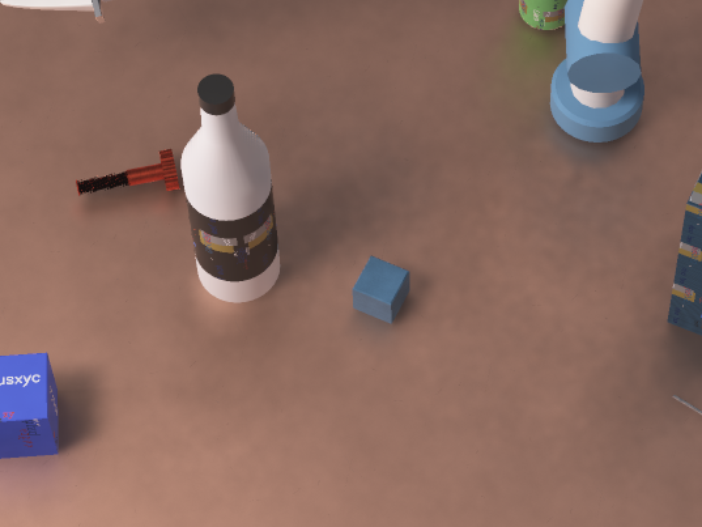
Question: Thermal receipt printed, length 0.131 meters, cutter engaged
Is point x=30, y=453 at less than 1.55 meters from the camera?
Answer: no

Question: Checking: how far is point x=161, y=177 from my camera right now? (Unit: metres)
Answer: 2.48 meters

